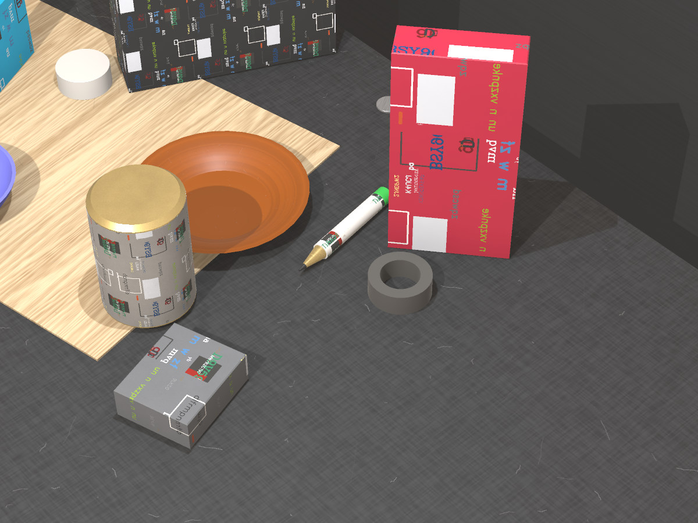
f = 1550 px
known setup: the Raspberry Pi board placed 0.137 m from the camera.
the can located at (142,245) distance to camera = 1.13 m
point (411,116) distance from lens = 1.161 m
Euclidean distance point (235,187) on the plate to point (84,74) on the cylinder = 0.195 m
